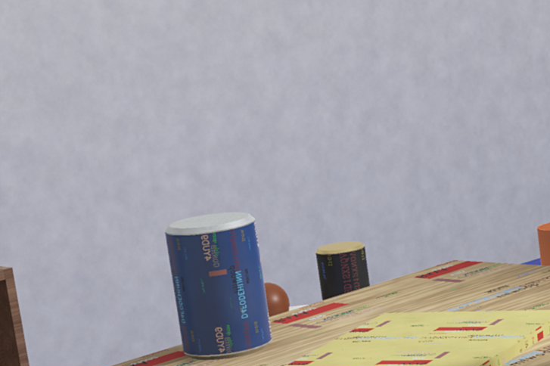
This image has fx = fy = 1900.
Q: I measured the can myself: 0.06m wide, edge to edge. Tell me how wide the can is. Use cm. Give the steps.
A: Actual size = 6.0 cm, as given
Answer: 6.0 cm
